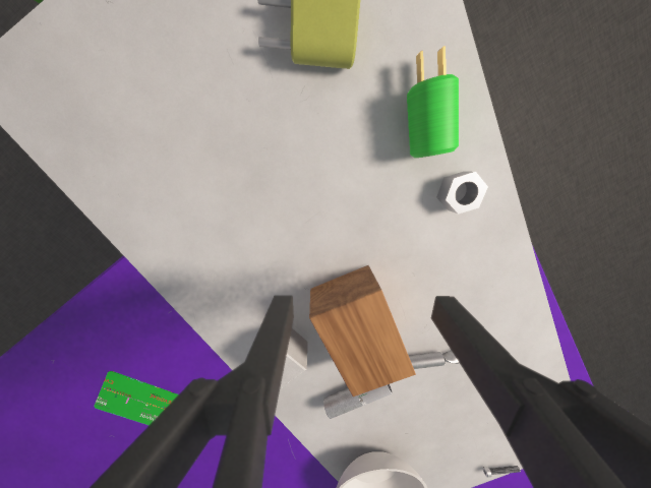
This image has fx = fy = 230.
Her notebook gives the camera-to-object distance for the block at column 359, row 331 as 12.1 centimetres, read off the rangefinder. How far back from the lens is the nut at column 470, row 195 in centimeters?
12.6
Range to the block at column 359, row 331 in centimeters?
12.1
